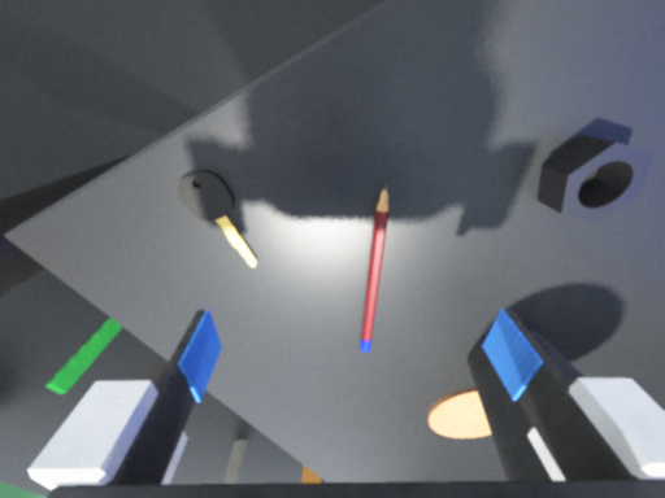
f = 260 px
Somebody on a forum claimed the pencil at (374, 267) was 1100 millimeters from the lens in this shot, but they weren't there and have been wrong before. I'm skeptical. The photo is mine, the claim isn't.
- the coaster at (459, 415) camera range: 243 millimeters
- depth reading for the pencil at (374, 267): 150 millimeters
